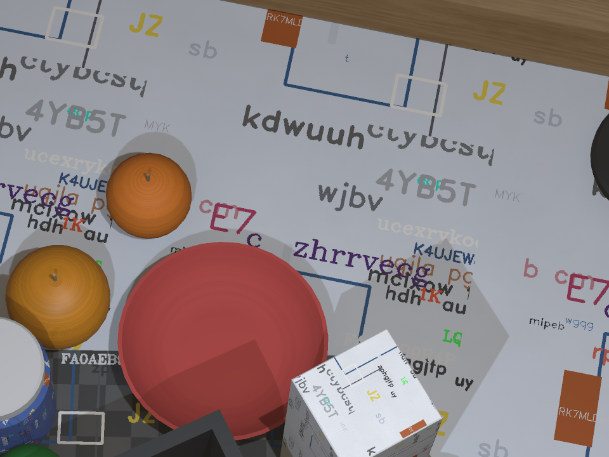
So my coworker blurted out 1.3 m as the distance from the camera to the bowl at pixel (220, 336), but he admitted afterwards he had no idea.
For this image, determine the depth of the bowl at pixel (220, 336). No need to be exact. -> The z-distance from the camera to the bowl at pixel (220, 336) is 1.6 m.
